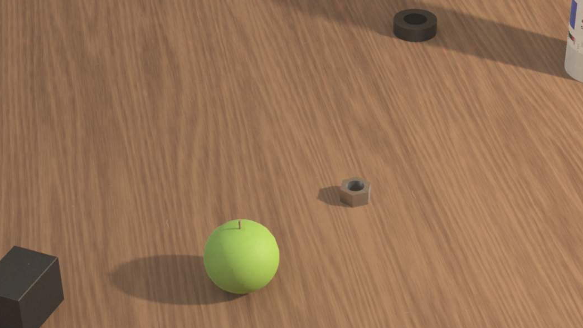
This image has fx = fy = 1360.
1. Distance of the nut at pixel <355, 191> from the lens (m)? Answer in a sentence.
The range from the camera to the nut at pixel <355, 191> is 1.51 m.
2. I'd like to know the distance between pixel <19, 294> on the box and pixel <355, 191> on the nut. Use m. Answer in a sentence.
Going straight from pixel <19, 294> on the box to pixel <355, 191> on the nut covers 0.4 m.
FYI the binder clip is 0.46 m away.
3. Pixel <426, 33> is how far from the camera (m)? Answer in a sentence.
The depth of pixel <426, 33> is 1.82 m.
